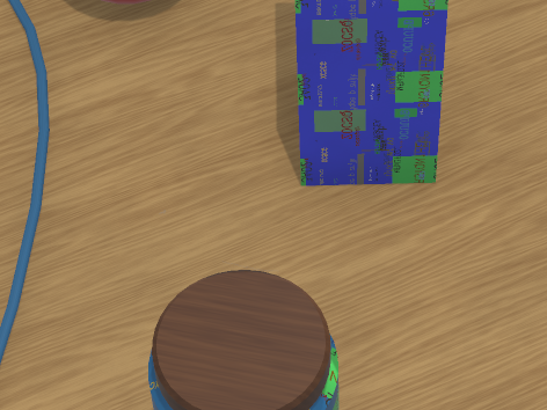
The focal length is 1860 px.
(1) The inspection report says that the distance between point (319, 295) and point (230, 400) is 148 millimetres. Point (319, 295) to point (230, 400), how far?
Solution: 148 millimetres.
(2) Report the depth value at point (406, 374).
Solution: 692 millimetres.
